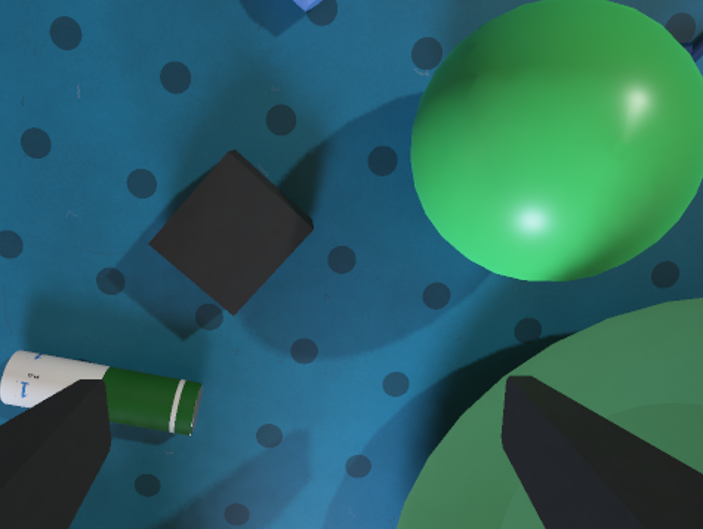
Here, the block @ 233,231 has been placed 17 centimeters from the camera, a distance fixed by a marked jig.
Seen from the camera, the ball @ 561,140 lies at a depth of 12 centimeters.
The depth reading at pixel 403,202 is 19 centimeters.
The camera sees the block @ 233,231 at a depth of 17 centimeters.
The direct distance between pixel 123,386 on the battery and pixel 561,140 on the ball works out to 15 centimeters.
